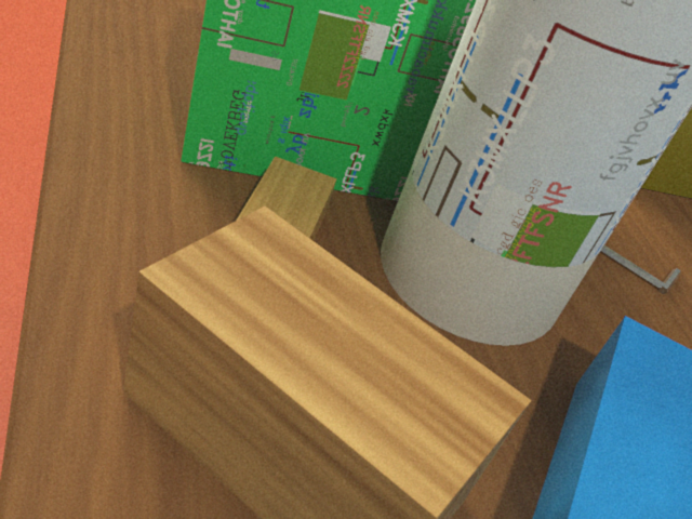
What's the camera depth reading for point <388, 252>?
It's 0.298 m away.
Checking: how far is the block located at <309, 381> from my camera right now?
That's 0.185 m.
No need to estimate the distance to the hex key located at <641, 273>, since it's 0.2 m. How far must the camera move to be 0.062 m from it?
That would be 0.138 m.
